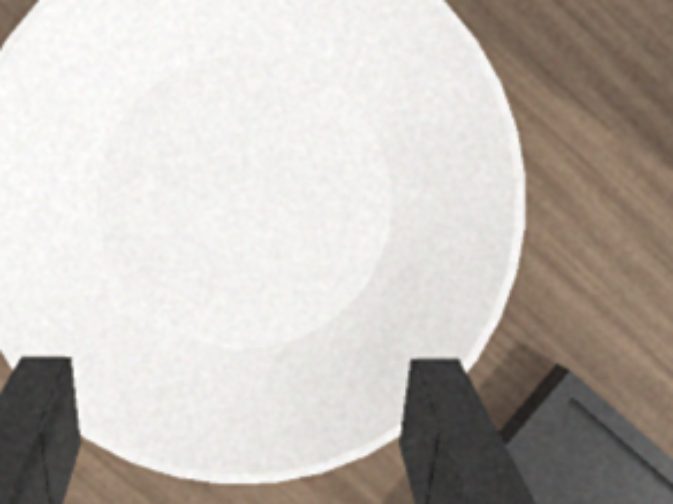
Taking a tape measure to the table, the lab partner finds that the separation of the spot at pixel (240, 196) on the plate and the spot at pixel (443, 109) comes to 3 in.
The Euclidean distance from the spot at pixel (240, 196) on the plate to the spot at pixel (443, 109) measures 3 in.
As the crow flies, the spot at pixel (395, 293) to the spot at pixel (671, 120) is 5 in.
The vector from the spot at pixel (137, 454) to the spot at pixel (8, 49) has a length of 5 in.
